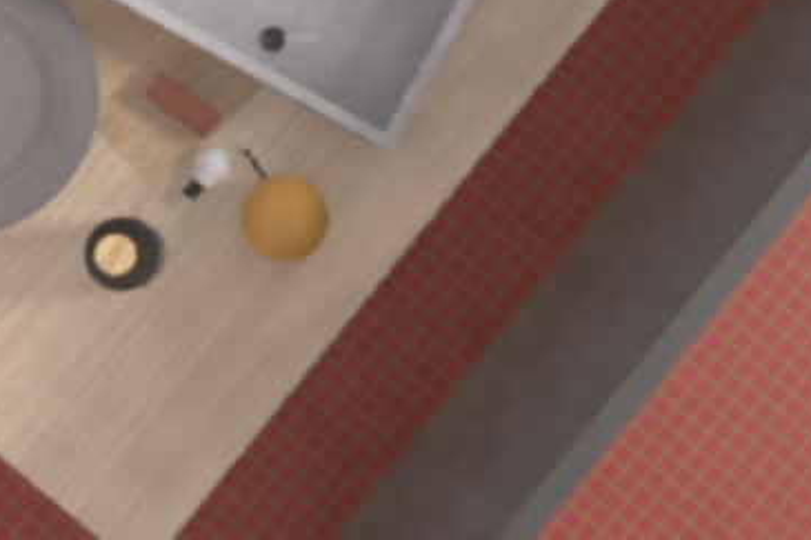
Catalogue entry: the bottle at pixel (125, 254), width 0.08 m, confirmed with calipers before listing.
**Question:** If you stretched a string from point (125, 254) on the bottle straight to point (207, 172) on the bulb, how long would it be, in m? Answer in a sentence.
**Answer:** As the crow flies, point (125, 254) on the bottle to point (207, 172) on the bulb is 0.27 m.

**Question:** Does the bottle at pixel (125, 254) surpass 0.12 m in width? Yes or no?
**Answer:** No.

